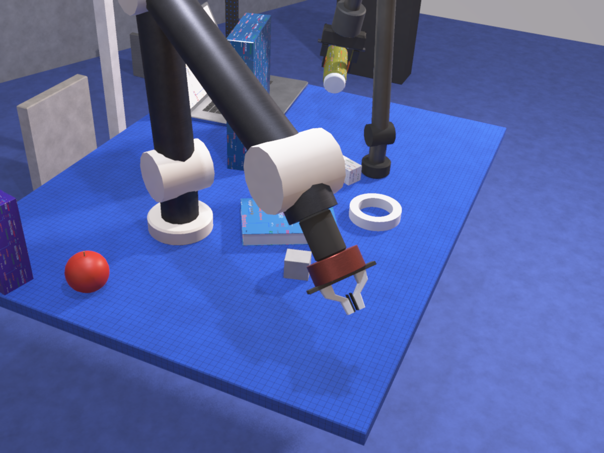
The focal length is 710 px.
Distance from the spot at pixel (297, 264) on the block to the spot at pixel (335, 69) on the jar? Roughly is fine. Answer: 26 in
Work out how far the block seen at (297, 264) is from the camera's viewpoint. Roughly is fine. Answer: 52 in
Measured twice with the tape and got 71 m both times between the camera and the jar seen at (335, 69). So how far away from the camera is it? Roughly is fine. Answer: About 71 in, going by the photo. Is 71 m a typo?
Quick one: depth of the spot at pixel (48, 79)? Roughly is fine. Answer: 169 in
